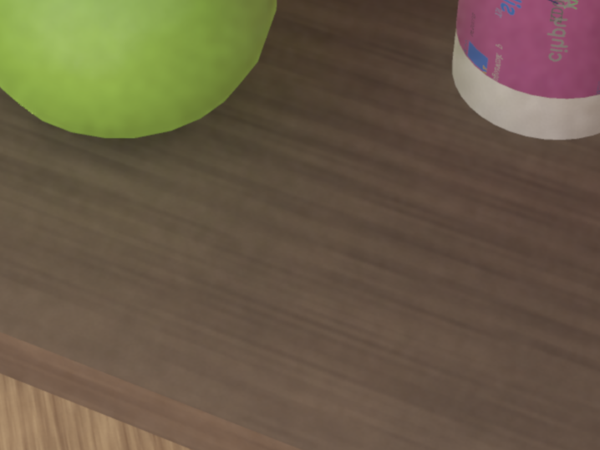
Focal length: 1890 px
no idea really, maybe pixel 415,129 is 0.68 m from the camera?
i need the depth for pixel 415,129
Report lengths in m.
0.508
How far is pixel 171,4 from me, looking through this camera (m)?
0.452
